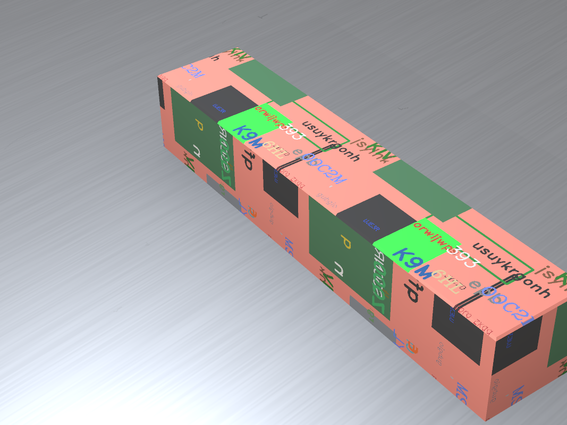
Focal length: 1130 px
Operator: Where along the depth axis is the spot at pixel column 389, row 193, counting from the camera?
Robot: 416 mm
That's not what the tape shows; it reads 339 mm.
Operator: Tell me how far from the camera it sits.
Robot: 339 mm
